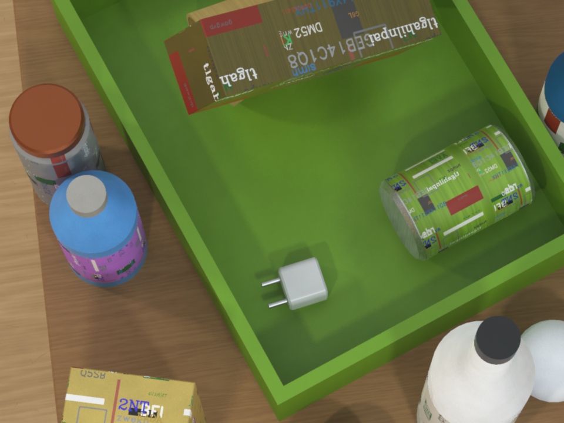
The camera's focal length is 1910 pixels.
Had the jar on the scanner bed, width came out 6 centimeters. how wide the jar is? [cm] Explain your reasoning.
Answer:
Actual size = 6.0 cm (from the question)
No estimate is needed, so the answer is 6.0 cm.
